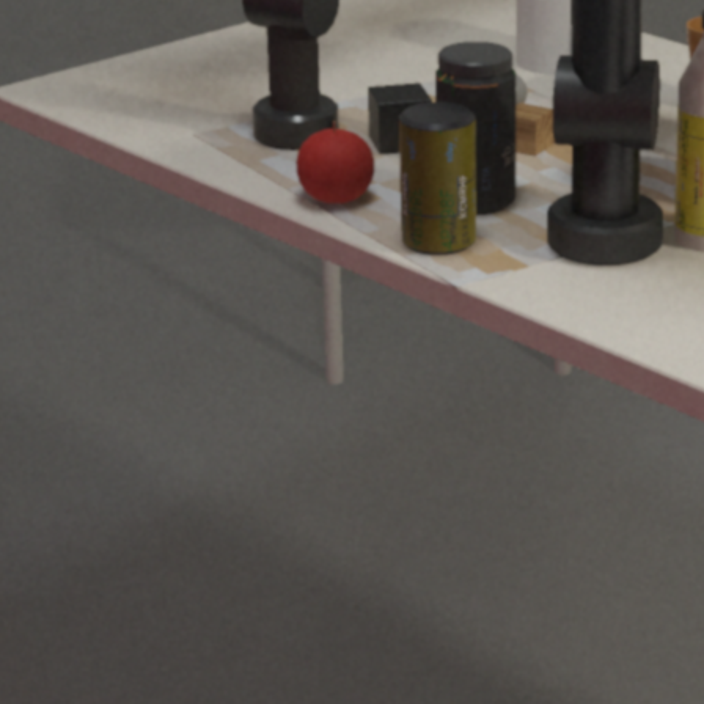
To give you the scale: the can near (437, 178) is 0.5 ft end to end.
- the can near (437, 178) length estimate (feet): 0.5
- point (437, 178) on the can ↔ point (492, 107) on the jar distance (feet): 0.4
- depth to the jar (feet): 7.8
